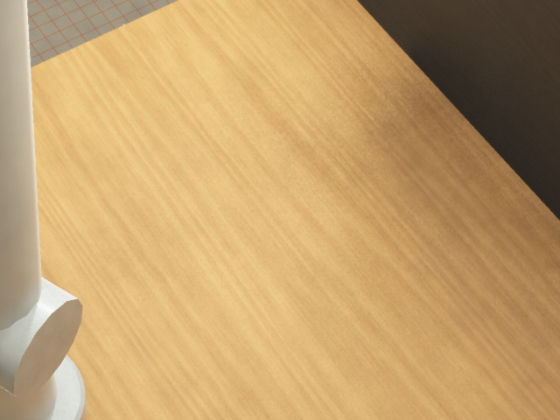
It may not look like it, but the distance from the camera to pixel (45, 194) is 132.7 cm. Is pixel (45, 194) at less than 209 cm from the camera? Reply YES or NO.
YES

